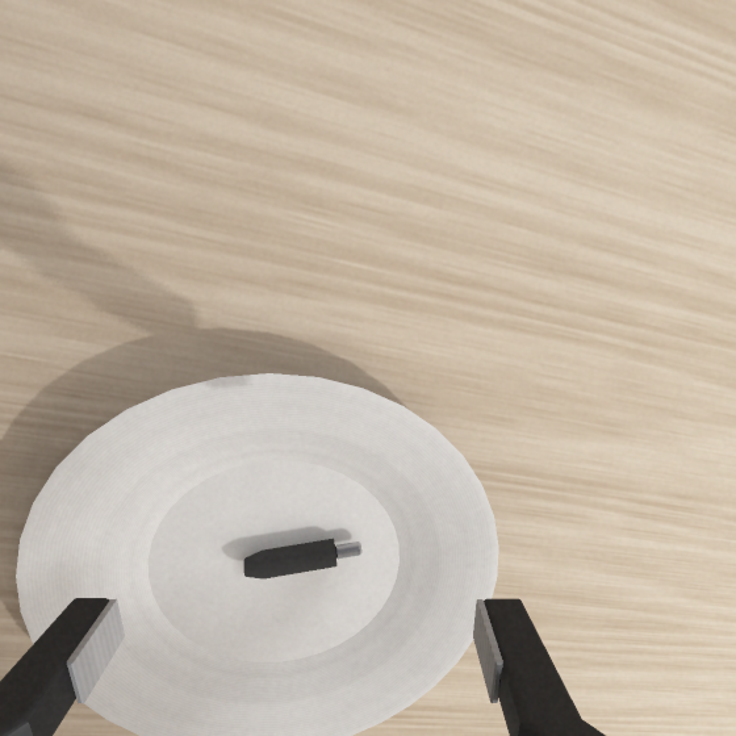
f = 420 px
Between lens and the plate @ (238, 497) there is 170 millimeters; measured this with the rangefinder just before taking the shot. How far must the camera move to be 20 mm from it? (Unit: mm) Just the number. 150
